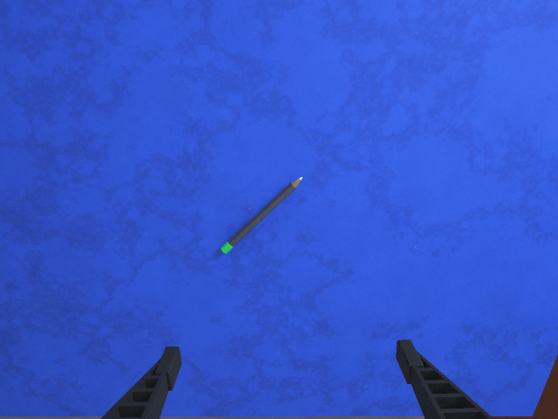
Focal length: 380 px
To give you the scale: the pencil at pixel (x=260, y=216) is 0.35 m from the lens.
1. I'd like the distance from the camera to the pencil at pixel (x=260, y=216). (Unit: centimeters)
35
